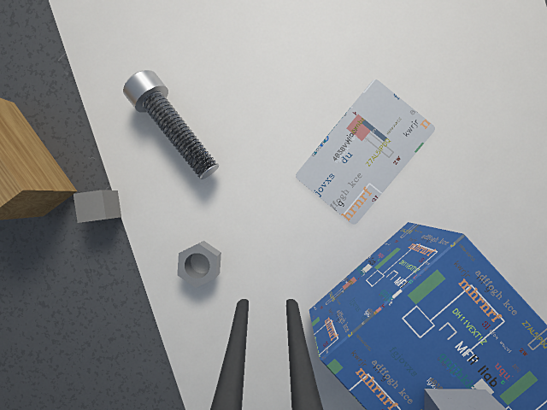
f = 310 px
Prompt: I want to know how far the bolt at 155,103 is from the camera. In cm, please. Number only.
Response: 19.5

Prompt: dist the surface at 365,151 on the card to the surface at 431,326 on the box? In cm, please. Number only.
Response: 11.4

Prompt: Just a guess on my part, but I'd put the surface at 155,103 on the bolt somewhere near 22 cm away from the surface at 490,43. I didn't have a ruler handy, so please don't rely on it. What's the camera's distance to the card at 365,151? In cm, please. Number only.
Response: 20.9

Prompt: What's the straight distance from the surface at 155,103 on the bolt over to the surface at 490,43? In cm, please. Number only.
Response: 22.4

